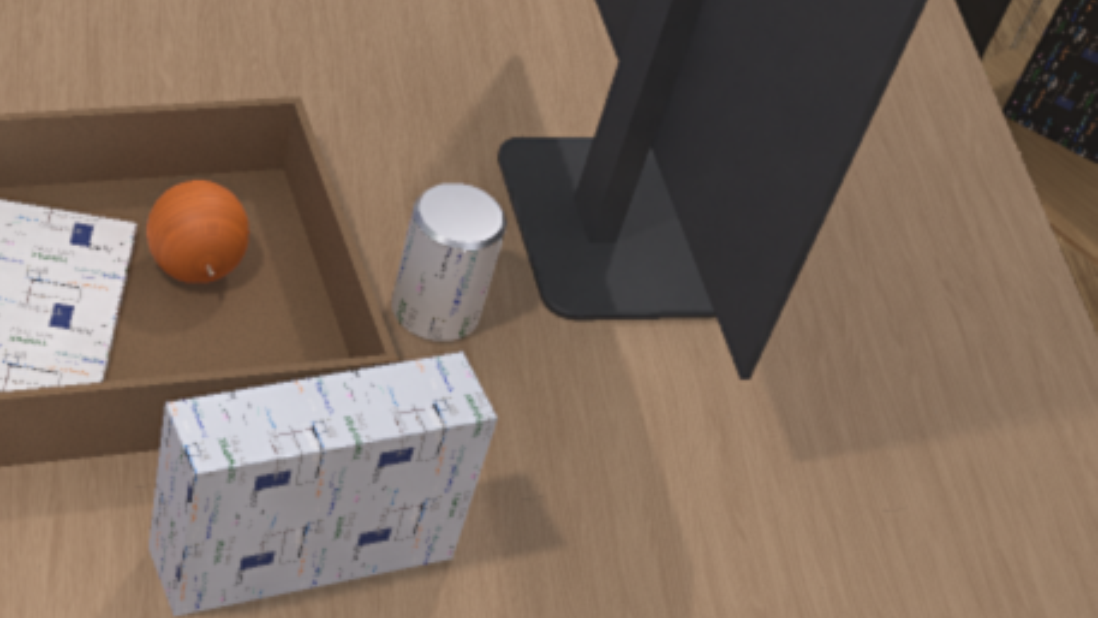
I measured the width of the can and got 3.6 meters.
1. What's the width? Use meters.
It looks closer to 0.07 meters, so I'd double-check that 3.6 meters.
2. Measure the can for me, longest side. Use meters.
My estimate is 0.13 meters.
